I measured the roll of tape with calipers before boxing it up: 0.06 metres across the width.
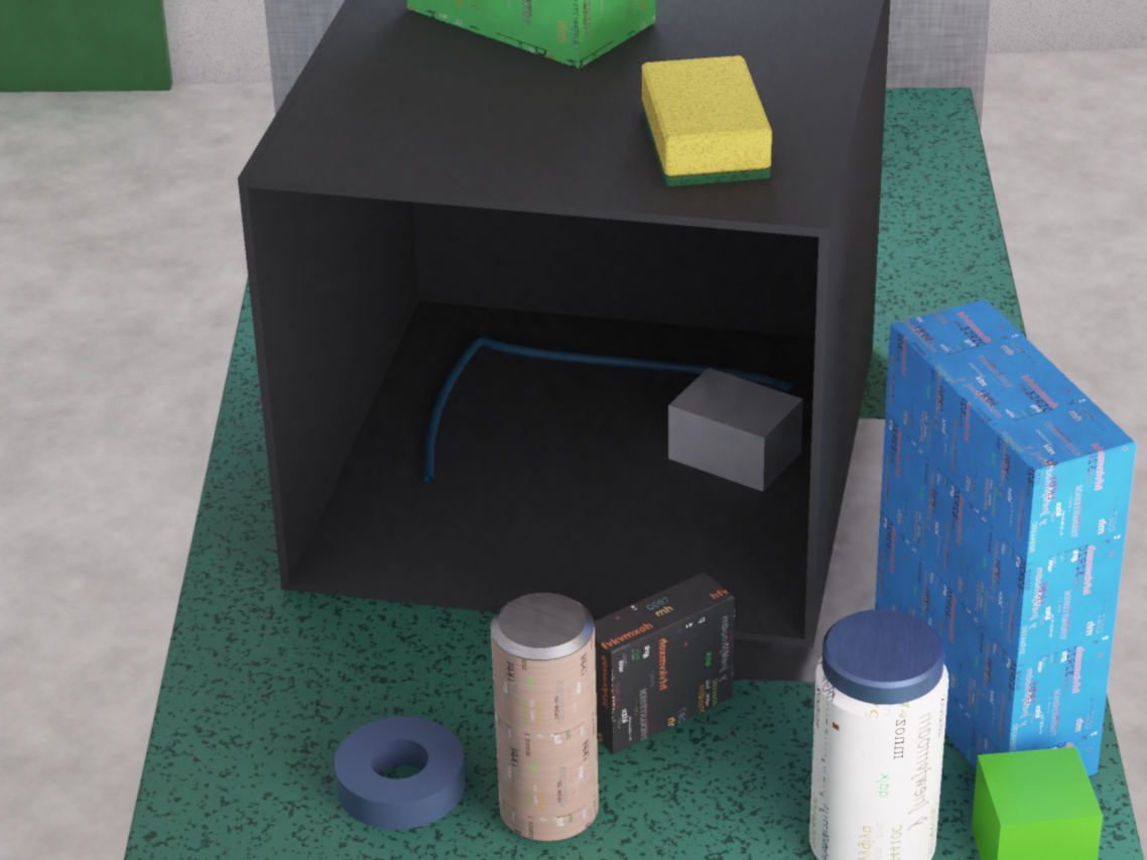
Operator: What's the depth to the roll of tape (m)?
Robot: around 1.26 metres
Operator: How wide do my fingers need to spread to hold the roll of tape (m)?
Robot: 0.06 metres
